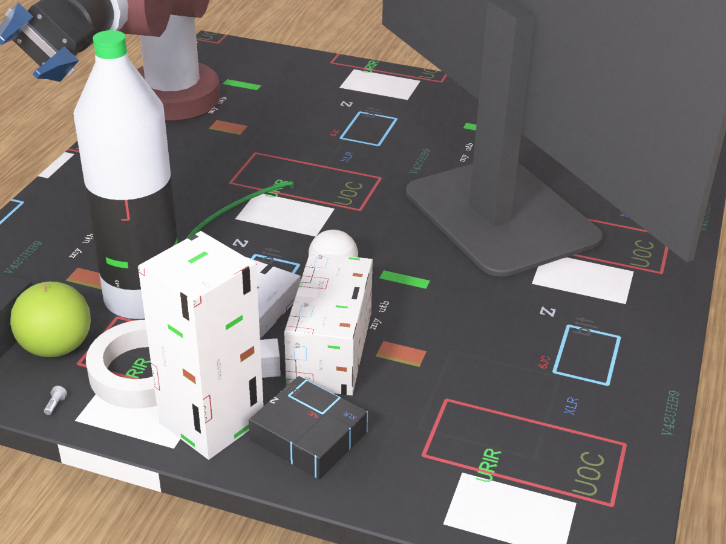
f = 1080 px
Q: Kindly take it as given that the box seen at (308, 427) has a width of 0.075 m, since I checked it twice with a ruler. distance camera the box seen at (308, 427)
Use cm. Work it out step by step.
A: True span ≈ 7.5 cm (as stated)
Endpoints: (268, 402), (350, 449)
Apparent span = √((350 − 268)² + (449 − 402)²) = 95 px
Distance = focal length × true span ÷ apparent span = 1080 × 7.5 ÷ 95 = 85.3 cm
